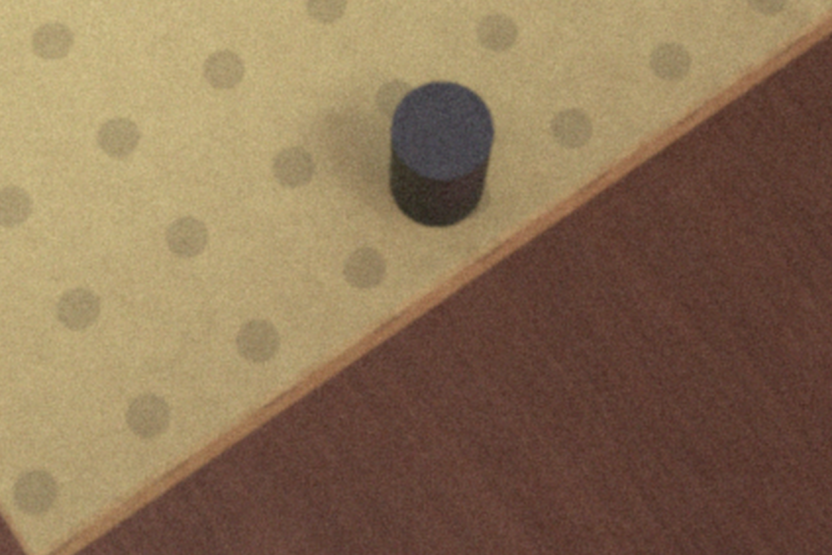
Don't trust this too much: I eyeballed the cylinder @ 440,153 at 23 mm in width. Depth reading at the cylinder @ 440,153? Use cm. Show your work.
True size ≈ 2.8 cm
Opposite edges: (391, 153), (489, 153)
Apparent size = 489 - 391 = 98 px
Focal length ≈ 1890 px
Distance from the camera = focal length × true size / apparent size = 1890 × 2.8 / 98 = 54.0 cm
